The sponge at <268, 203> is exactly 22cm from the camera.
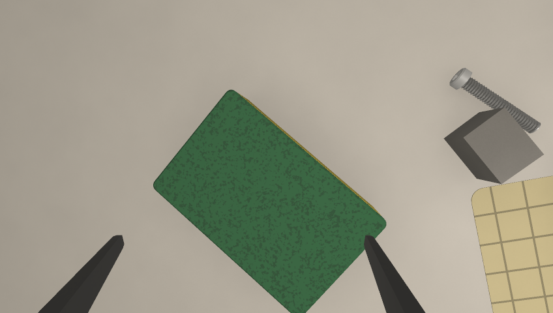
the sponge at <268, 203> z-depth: 22cm
